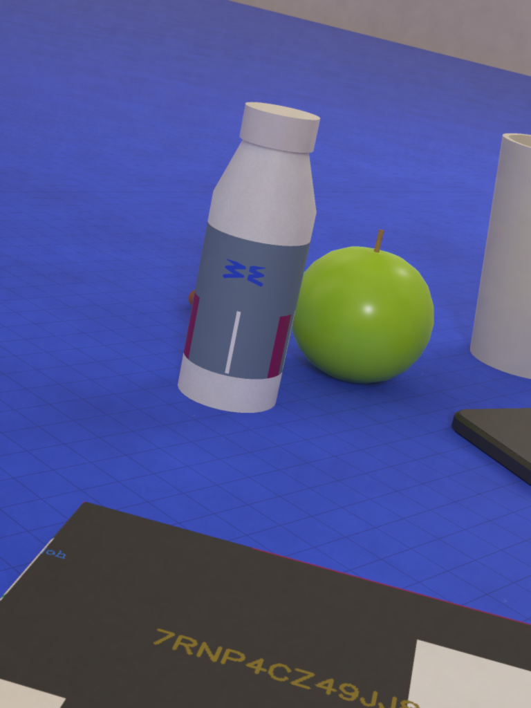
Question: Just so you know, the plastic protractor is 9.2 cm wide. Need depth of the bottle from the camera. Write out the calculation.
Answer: Physical span ≈ 4.2 cm
Opposite edges: (202, 248), (304, 268)
Span in the image = sqrt((304 - 202)^2 + (268 - 248)^2) = 104 px
Focal length ≈ 1180 px
Distance = focal length * physical span / span in the image = 1180 * 4.2 / 104 = 47.7 cm
